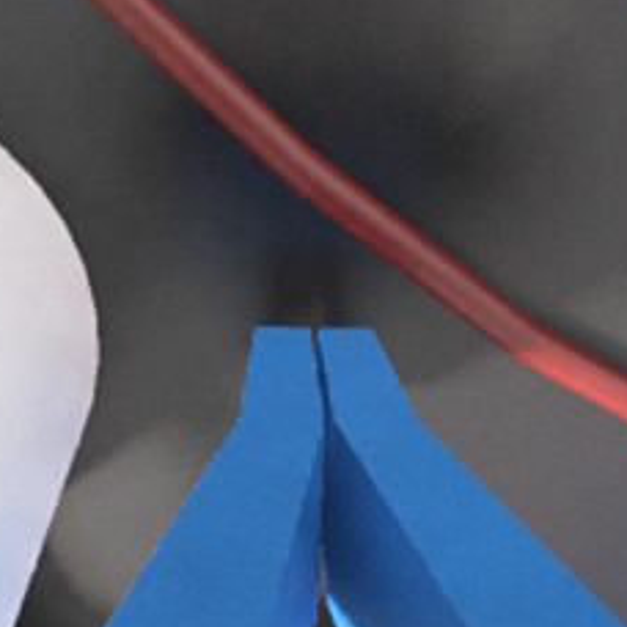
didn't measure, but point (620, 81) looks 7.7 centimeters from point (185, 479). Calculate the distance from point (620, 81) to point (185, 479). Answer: 8.7 centimeters.
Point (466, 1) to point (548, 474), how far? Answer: 7.3 centimeters.
